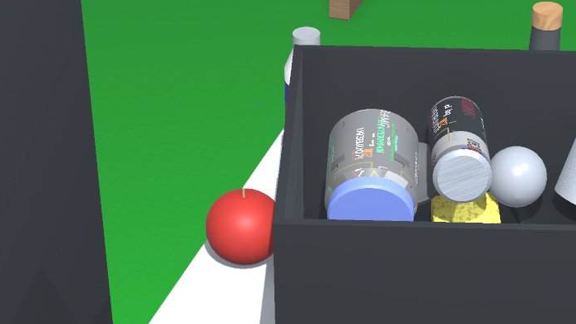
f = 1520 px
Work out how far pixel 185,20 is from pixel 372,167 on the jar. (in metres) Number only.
2.7
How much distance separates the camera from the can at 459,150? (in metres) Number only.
1.34
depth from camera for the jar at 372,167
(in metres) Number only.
1.33
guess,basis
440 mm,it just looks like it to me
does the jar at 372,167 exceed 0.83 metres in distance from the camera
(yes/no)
yes
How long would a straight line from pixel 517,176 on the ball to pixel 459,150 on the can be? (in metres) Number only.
0.08
